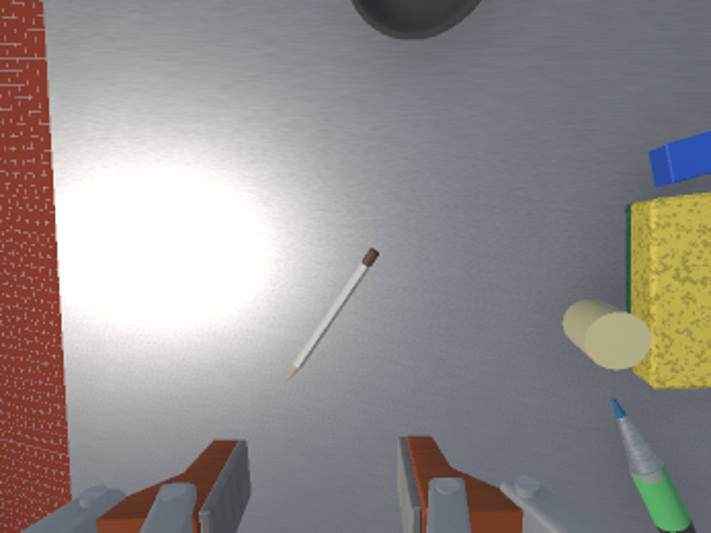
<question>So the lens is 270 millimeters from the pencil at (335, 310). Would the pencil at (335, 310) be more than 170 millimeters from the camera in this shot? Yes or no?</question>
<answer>yes</answer>
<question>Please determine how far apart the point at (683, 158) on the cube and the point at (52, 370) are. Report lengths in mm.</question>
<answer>about 1784 millimeters</answer>
